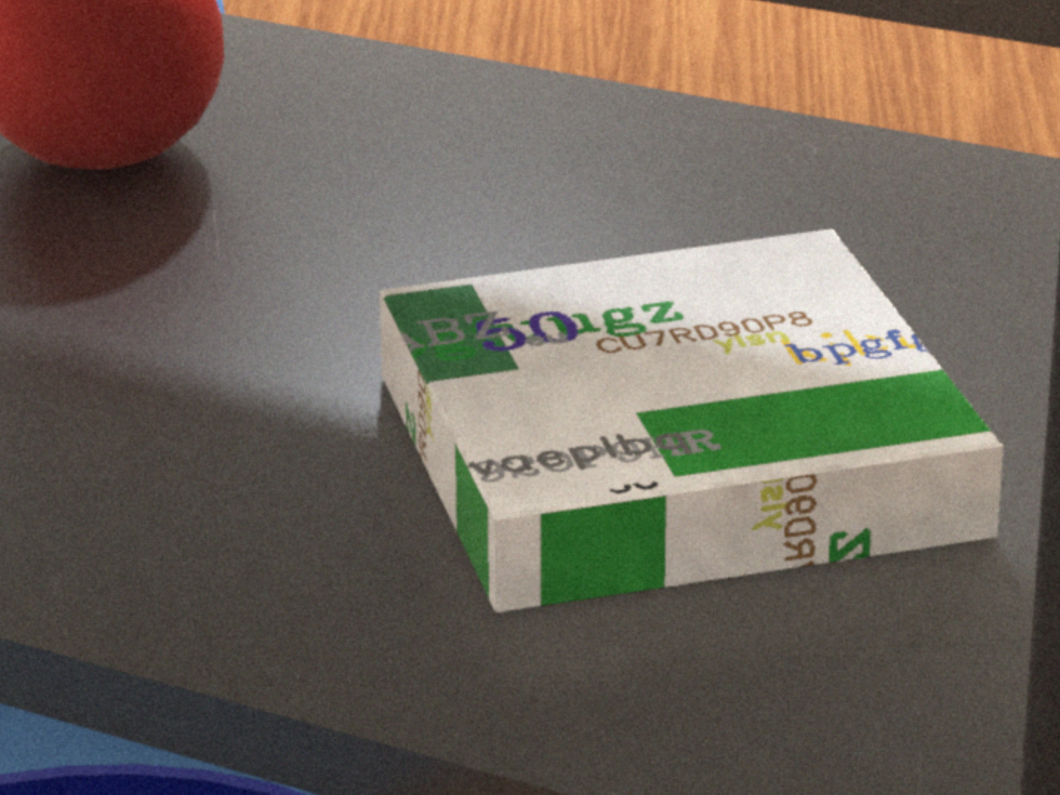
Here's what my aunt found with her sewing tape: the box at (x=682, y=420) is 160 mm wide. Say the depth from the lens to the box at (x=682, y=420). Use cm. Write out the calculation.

Real size = 16.0 cm (as stated)
Edge pixels: (419, 454), (945, 375)
Size in pixels = sqrt((945 - 419)^2 + (454 - 375)^2) = 532 px
Focal length ≈ 3340 px
Depth = focal length * real size / size in pixels = 3340 * 16.0 / 532 = 100.5 cm
